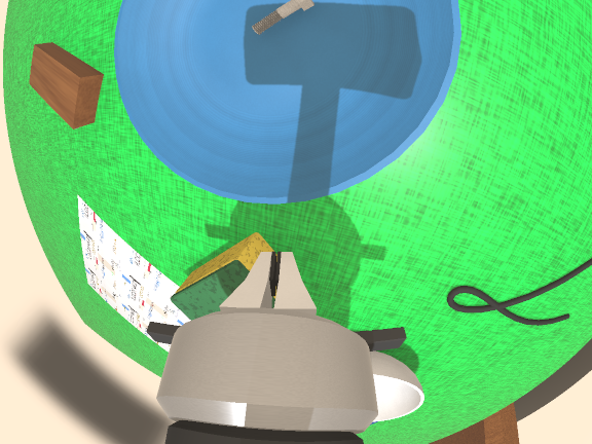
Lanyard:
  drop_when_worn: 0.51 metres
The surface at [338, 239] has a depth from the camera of 0.15 metres.
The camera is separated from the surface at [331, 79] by 0.1 metres.
